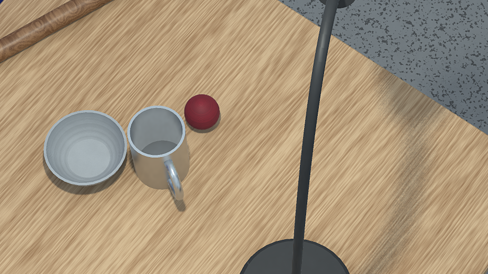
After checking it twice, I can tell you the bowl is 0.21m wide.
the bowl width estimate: 0.21m
